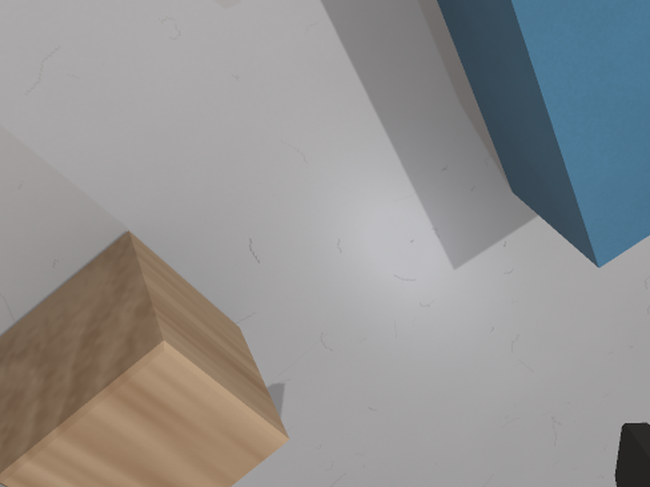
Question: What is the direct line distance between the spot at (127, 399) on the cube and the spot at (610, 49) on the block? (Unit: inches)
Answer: approximately 4.4 inches

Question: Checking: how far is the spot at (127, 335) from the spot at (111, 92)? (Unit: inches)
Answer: approximately 1.9 inches

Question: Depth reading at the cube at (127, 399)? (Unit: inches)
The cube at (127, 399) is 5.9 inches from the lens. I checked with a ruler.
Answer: 5.9 inches

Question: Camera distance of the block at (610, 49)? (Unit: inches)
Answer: approximately 6 inches

